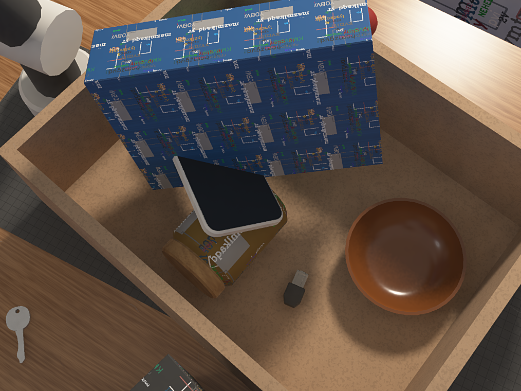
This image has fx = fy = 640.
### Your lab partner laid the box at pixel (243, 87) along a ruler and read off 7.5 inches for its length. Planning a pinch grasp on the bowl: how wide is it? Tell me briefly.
4 inches wide.

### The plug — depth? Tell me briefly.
That's 21.3 inches.

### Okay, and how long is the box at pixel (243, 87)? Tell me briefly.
Based on your figure, 7.5 inches.

